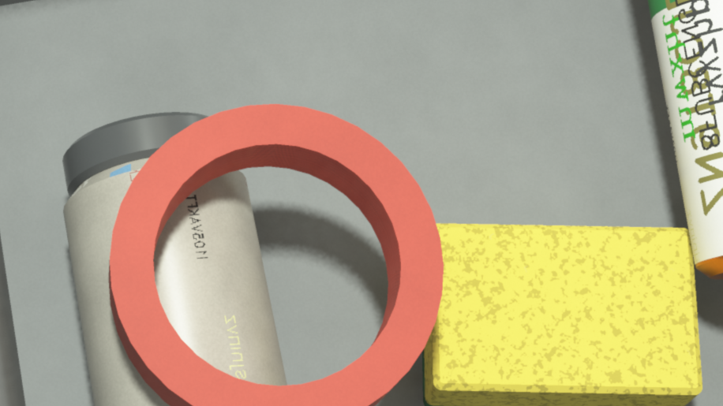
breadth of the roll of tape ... 102 mm
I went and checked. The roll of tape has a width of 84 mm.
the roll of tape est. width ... 84 mm
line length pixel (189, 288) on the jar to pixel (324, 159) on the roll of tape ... 49 mm
